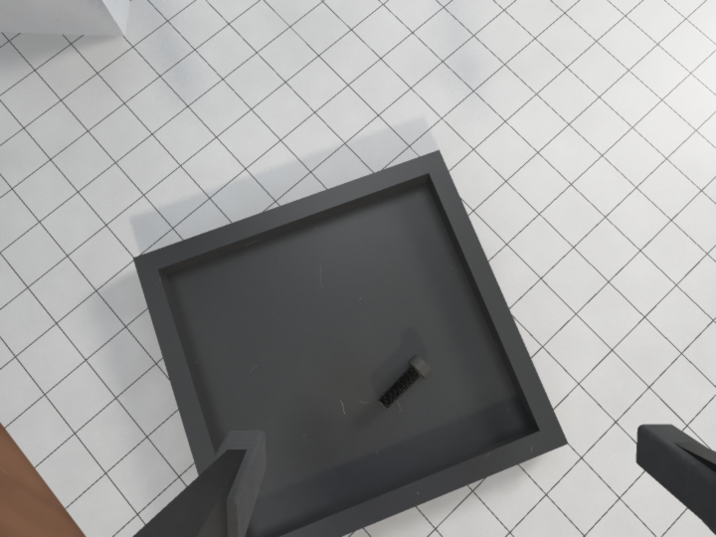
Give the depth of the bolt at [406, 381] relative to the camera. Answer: 0.204 m
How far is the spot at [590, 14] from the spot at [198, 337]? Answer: 0.218 m
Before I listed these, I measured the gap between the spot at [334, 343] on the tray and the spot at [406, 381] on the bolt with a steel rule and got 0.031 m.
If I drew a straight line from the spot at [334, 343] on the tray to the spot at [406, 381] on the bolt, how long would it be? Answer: 0.031 m
